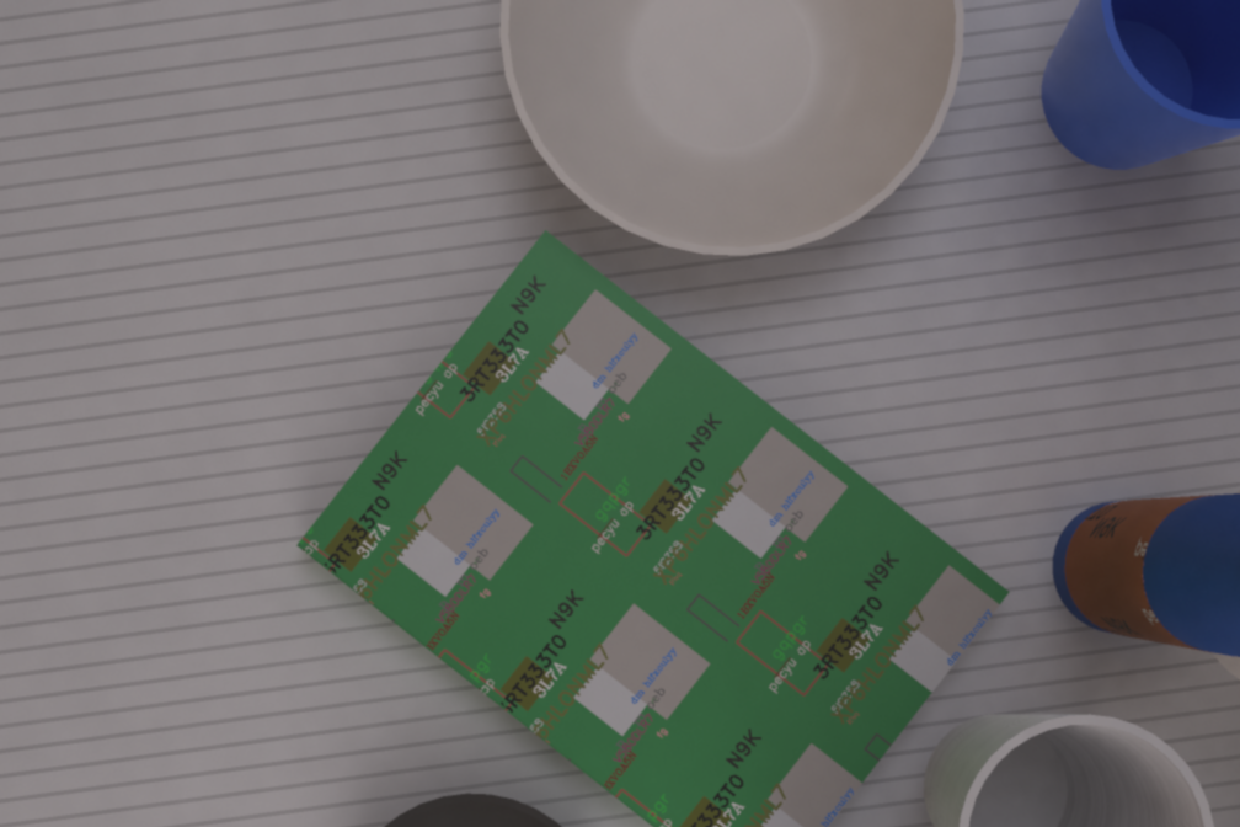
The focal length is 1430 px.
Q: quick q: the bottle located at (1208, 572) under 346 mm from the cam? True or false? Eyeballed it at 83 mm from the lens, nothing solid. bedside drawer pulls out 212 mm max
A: false
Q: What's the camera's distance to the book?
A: roughly 534 mm
